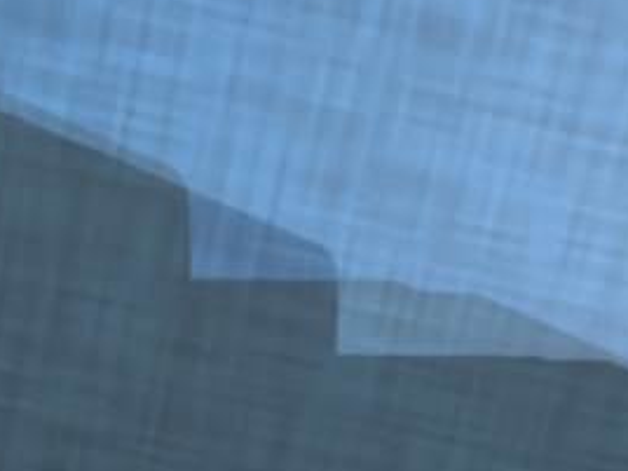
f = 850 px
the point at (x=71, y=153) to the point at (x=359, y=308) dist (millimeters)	34
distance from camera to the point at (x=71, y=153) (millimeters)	89
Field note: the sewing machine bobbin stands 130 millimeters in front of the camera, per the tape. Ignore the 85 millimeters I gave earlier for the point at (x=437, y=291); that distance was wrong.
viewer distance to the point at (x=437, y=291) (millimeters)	89
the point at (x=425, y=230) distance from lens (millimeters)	88
